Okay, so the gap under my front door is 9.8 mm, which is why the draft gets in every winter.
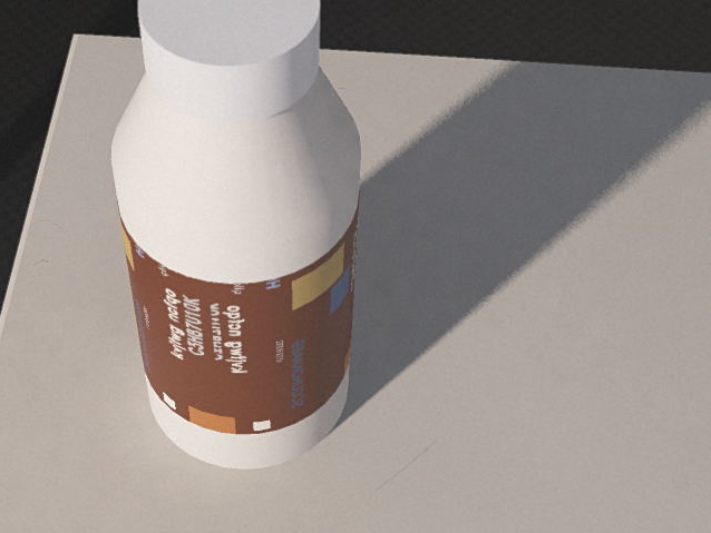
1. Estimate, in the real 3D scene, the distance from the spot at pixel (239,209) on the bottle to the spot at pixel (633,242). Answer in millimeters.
That's roughly 142 mm.
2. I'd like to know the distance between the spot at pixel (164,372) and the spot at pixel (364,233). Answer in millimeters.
81 mm or so.
